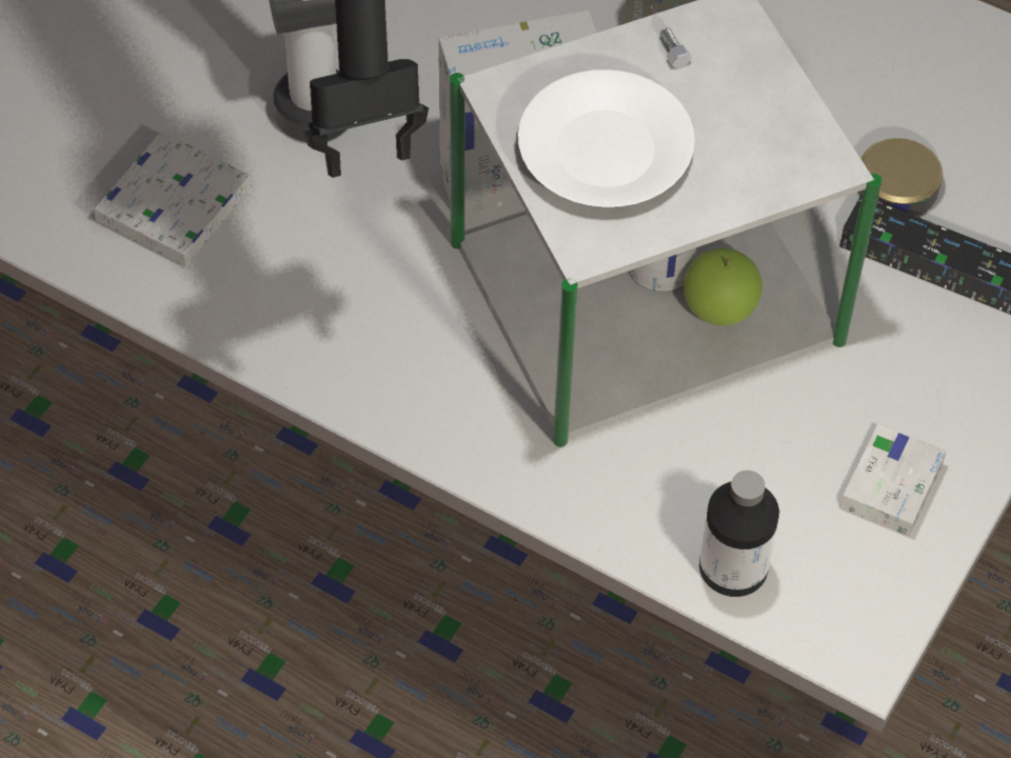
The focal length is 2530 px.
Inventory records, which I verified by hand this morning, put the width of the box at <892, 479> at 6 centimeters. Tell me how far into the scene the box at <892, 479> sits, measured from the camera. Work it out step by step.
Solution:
Physical span ≈ 6.0 cm, as given
Opposite edges: (857, 464), (927, 494)
Span in the image = √((927 − 857)² + (494 − 464)²) = 76 px
Depth = focal length × physical span ÷ span in the image = 2530 × 6.0 ÷ 76 = 199.7 cm
